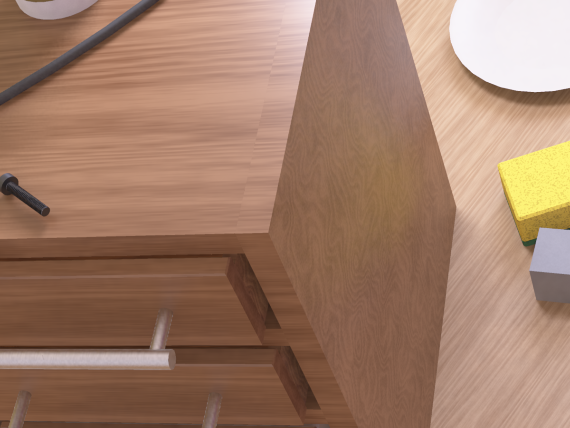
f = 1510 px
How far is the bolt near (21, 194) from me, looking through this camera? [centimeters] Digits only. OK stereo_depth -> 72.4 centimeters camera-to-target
72.4
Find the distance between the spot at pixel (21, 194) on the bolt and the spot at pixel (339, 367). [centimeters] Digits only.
18.8
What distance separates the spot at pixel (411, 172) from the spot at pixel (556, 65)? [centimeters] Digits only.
24.1
